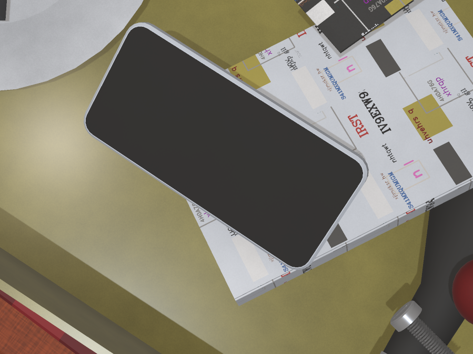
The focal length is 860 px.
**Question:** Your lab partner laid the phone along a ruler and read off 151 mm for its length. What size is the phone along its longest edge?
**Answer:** 151 mm.

